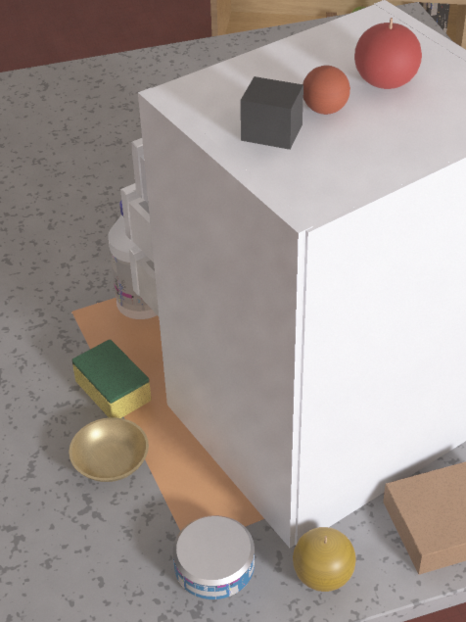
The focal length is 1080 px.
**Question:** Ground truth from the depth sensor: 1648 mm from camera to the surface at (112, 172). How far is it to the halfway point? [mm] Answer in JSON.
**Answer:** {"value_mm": 824}

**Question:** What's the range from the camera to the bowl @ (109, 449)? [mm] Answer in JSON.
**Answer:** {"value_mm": 1264}

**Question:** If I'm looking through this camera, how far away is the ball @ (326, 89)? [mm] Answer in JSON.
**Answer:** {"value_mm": 943}

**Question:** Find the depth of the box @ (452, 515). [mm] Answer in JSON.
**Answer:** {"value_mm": 1150}

